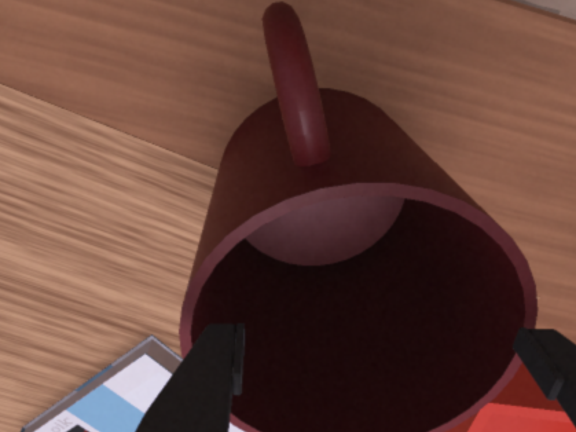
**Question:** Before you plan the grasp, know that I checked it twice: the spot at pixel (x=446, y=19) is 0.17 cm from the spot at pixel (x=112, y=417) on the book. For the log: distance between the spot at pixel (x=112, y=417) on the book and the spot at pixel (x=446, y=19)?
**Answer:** I think there's been a mix-up: it looks like 27.3 cm, not 0.17 cm.

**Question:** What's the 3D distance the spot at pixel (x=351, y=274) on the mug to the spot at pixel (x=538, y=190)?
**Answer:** 9.9 cm

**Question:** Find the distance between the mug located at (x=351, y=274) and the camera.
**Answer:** 20.8 cm

